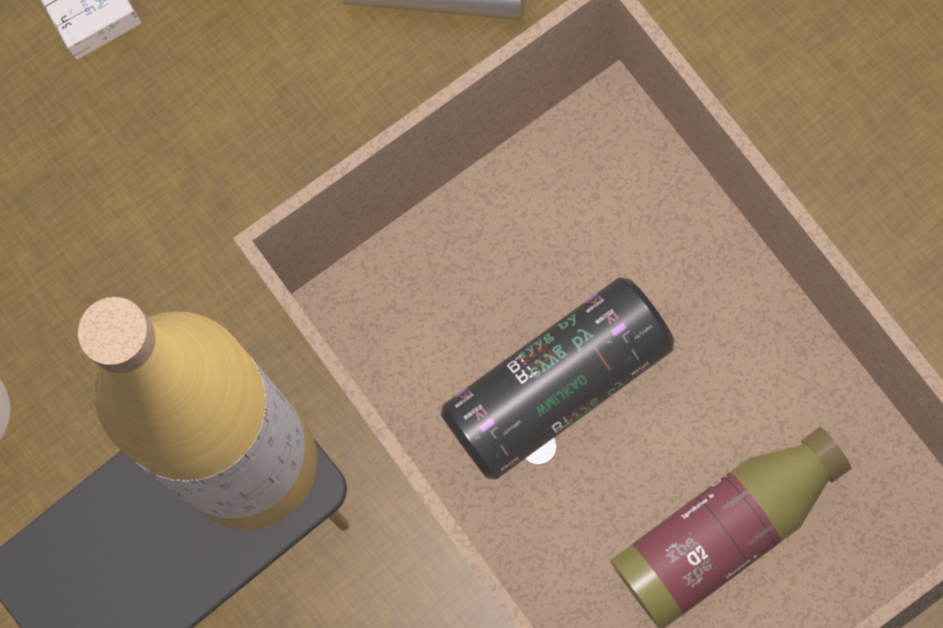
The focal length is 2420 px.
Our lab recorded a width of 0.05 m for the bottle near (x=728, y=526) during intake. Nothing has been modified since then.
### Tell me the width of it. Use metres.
0.05

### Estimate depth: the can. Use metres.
1.43

